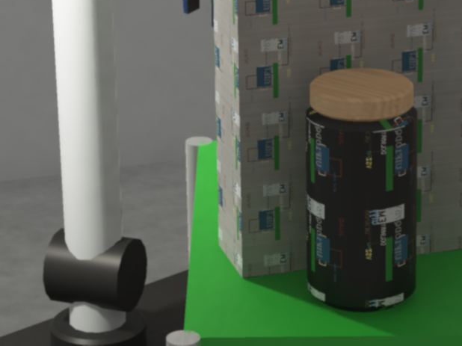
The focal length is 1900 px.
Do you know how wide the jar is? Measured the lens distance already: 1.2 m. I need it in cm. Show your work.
Depth ≈ 120.0 cm (as stated)
Edges: (306, 190), (416, 190)
Apparent size = 416 − 306 = 110 px
Actual size = depth × apparent size ÷ focal length = 120.0 × 110 ÷ 1900 = 6.9 cm
